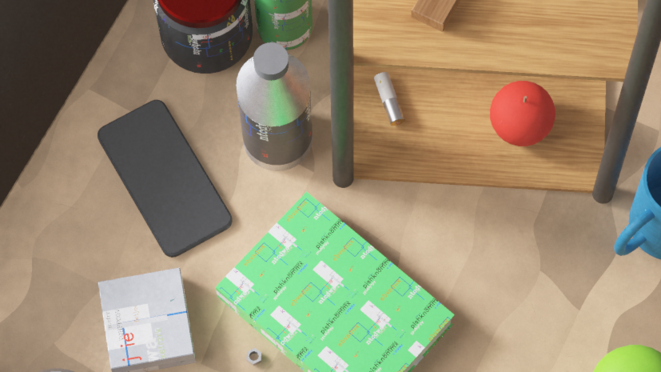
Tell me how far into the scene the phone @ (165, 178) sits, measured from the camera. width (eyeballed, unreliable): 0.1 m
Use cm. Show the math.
True span ≈ 7.1 cm
Endpoints: (131, 197), (197, 158)
Span in the image = √((197 − 131)² + (197 − 158)²) = 77 px
Focal length ≈ 2180 px
Depth = focal length × true span / span in the image = 2180 × 7.1 / 77 = 201.0 cm
